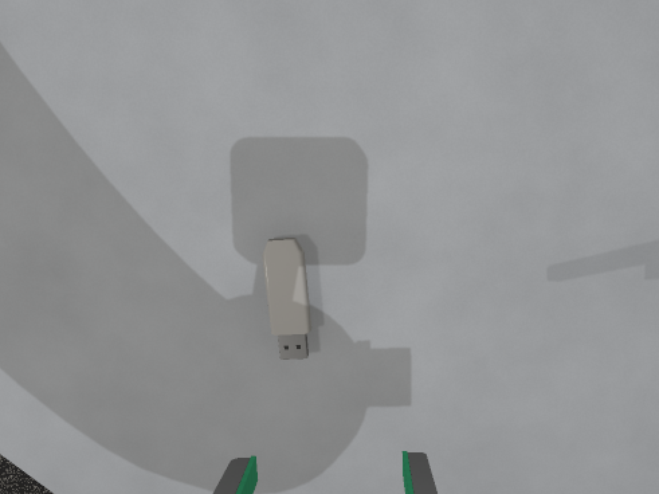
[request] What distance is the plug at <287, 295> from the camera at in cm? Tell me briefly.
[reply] Approximately 19.6 centimetres.
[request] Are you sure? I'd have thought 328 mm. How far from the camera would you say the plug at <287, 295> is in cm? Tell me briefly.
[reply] The camera is 19.6 centimetres from the plug at <287, 295>.
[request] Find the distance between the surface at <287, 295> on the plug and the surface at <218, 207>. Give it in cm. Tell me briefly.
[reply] Estimated: 4.7 centimetres.
